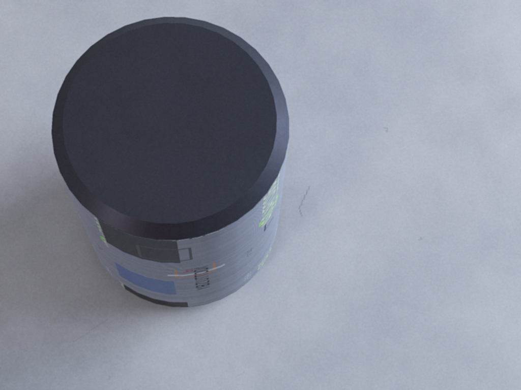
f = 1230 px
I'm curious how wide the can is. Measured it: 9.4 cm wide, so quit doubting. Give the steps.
True size: about 9.4 cm, as given
There's nothing to calculate: the width is 9.4 cm.
